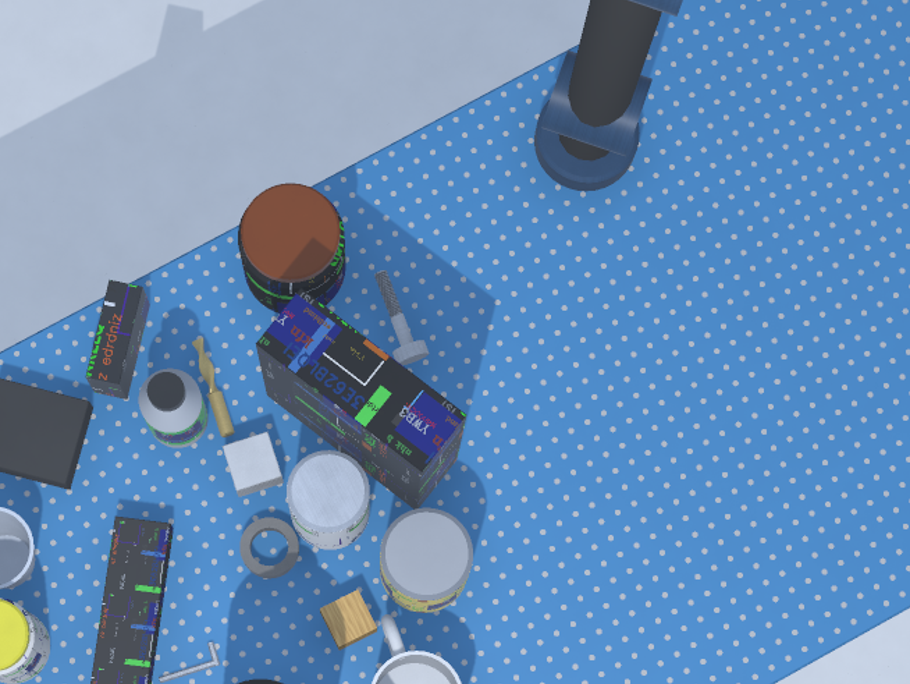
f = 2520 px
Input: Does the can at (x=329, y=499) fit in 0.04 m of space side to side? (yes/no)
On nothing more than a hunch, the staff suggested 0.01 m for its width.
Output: no
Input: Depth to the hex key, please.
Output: about 2.09 m
